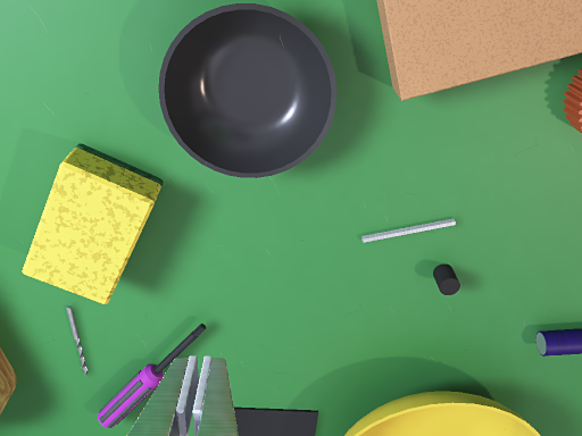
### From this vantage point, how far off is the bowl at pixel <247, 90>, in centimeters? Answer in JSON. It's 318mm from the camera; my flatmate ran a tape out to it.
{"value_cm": 31.8}

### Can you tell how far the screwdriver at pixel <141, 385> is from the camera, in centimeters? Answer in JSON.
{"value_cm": 41.1}

